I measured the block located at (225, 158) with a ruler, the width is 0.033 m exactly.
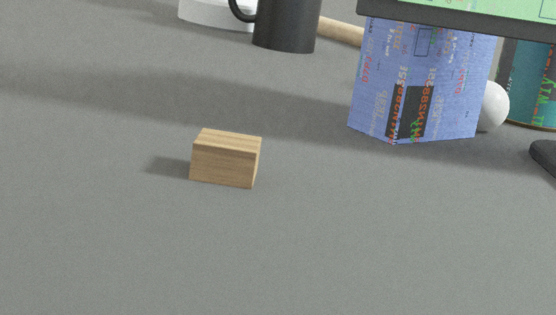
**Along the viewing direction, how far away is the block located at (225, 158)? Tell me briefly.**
0.364 m from the camera.

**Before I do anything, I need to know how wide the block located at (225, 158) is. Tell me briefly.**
According to the information above, 0.033 m.

